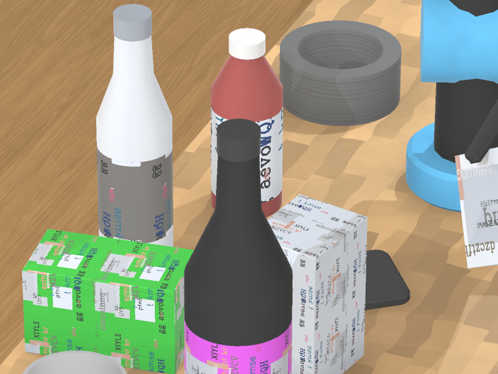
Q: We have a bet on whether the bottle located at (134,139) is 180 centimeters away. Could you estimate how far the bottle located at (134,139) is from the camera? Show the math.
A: Physical size ≈ 19.4 cm
Edges: (132, 4), (135, 241)
Size in the image = √((135 − 132)² + (241 − 4)²) = 237 px
Focal length ≈ 3200 px
Distance from the camera = focal length × physical size / size in the image = 3200 × 19.4 / 237 = 261.9 cm
